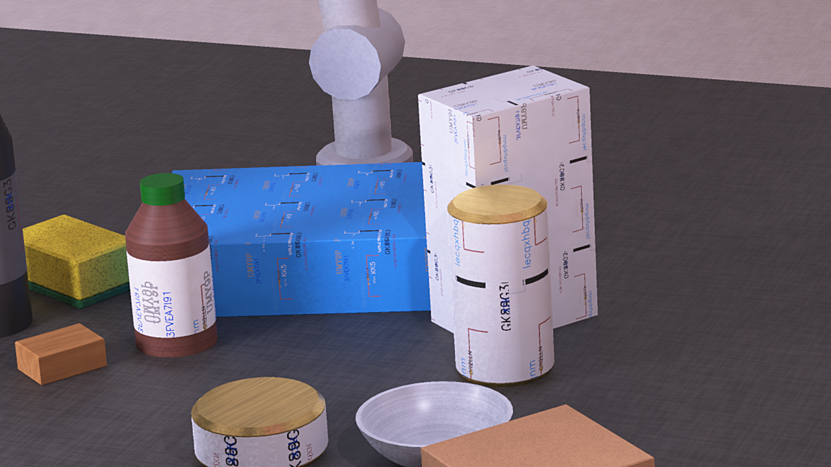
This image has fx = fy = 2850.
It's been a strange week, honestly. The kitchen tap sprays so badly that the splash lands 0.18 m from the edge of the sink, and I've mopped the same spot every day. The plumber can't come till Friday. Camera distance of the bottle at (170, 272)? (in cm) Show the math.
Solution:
Physical size ~ 12.7 cm
Opposite edges: (161, 173), (177, 356)
Size in pixels = sqrt((177 - 161)**2 + (356 - 173)**2) = 184 px
Distance = focal length * physical size / size in pixels = 2850 * 12.7 / 184 = 196.7 cm
